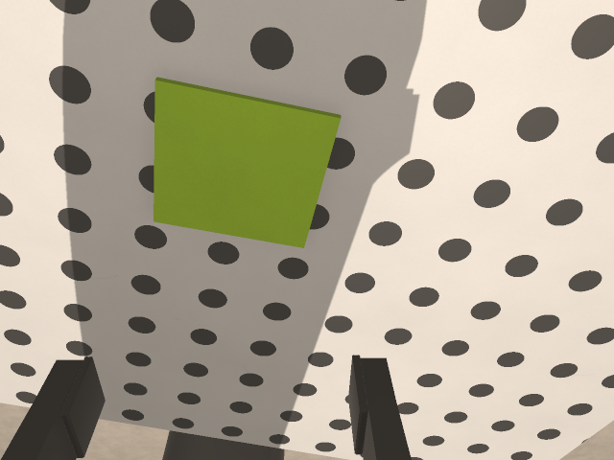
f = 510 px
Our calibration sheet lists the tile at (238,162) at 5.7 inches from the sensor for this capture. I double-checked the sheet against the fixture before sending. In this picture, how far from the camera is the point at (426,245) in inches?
It's 6.5 inches away.
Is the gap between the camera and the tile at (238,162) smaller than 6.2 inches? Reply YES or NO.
YES
